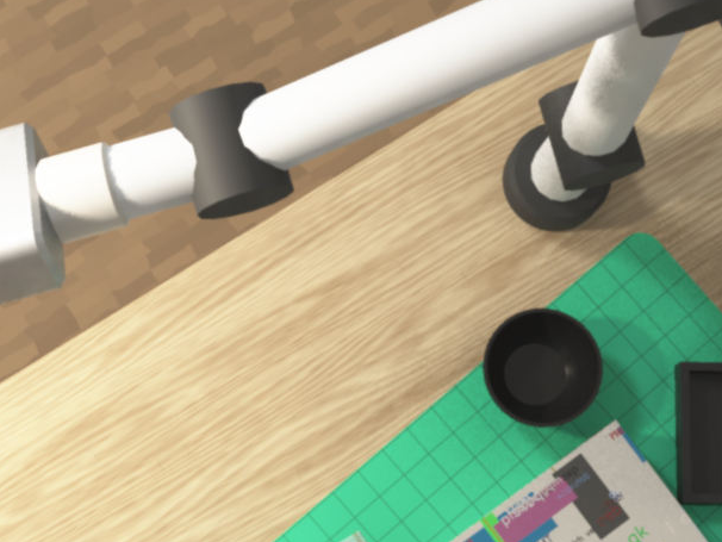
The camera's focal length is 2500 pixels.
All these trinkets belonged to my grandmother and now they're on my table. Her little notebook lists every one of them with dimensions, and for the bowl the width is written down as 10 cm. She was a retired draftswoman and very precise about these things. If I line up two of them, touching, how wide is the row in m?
0.2

